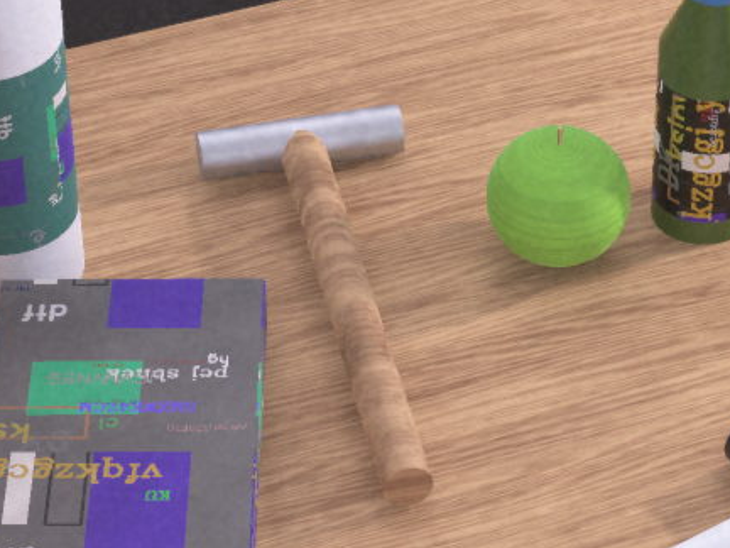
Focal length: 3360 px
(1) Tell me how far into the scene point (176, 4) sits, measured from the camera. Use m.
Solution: 2.16
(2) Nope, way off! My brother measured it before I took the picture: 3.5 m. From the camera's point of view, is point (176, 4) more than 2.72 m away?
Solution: yes
